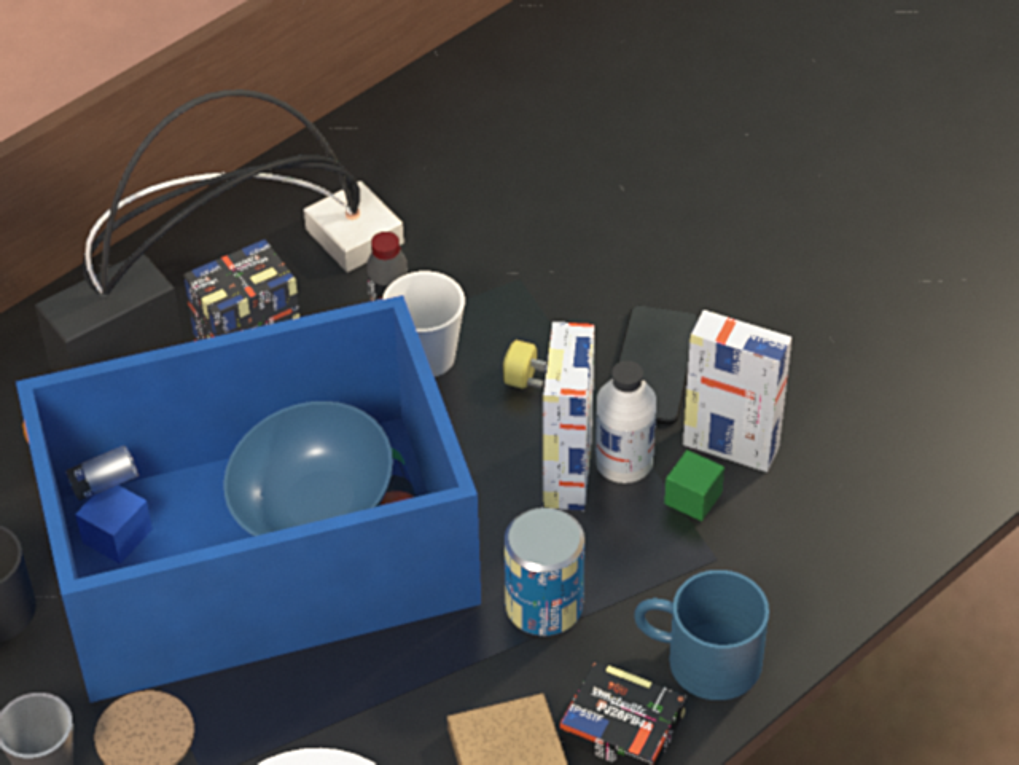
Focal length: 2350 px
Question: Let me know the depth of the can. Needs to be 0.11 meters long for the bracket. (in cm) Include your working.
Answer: Real span ≈ 12.5 cm
Edge pixels: (544, 509), (544, 635)
Span in the image = 635 - 509 = 126 px
Distance from the camera = focal length * real span / span in the image = 2350 * 12.5 / 126 = 233.1 cm
